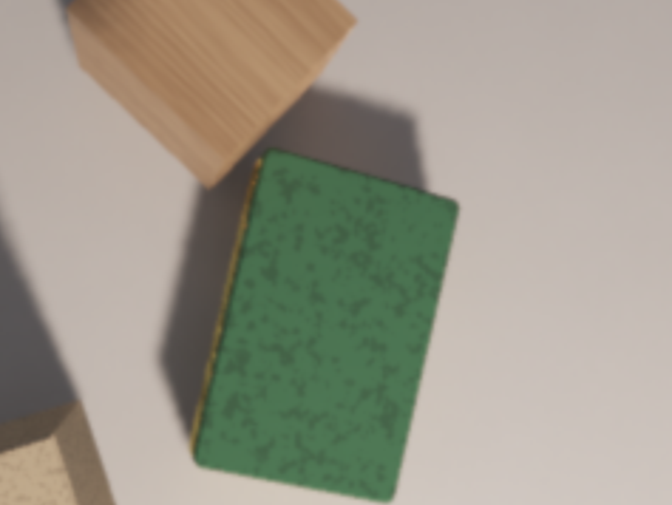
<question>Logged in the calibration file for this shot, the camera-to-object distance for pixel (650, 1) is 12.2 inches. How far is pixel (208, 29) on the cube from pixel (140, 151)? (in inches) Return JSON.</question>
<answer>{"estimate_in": 2.1}</answer>
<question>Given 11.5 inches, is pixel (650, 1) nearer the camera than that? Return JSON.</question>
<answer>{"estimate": false}</answer>
